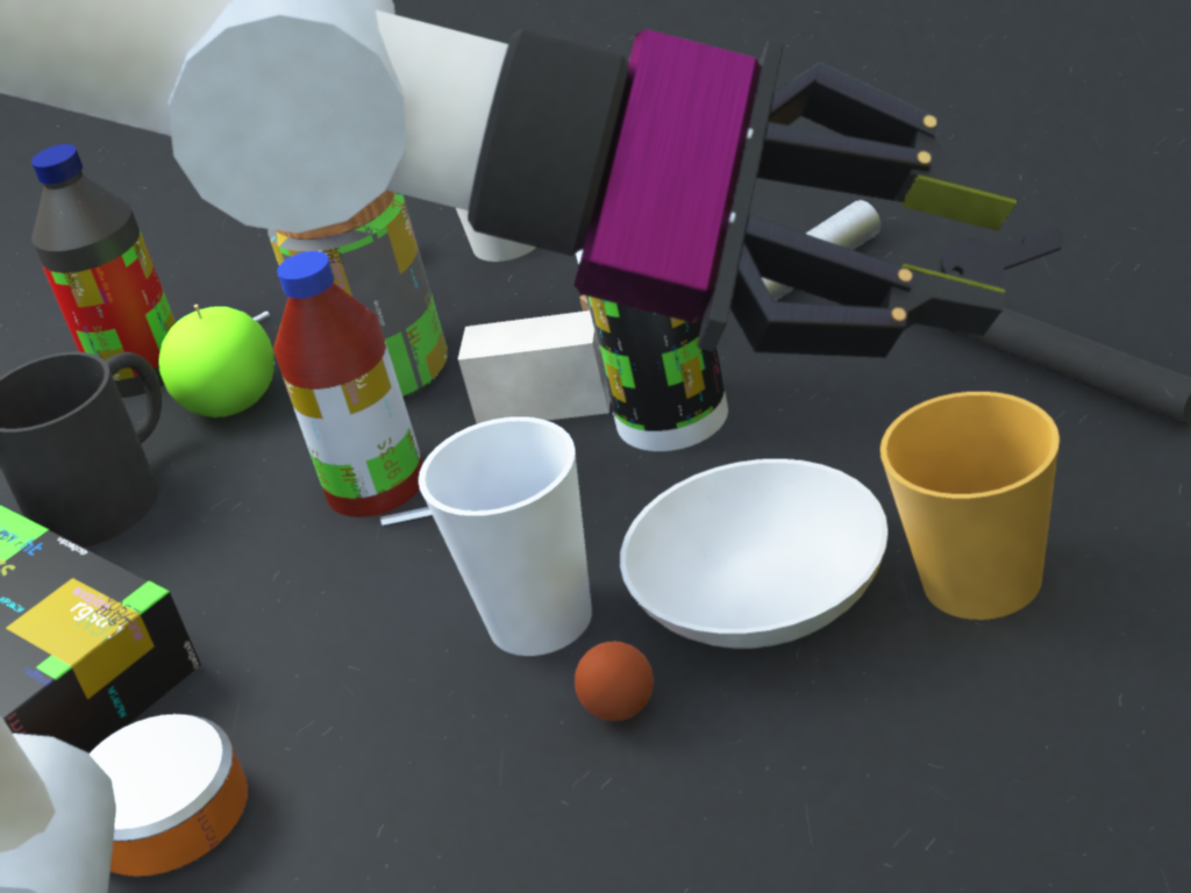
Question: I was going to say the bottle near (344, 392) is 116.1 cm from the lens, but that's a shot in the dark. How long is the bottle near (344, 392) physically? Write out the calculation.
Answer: Depth ≈ 110.3 cm
Edge pixels: (298, 253), (384, 512)
Span in the image = √((384 - 298)² + (512 - 253)²) = 273 px
Focal length ≈ 1880 px
True span = depth · span in the image / focal length = 110.3 · 273 / 1880 = 16.0 cm
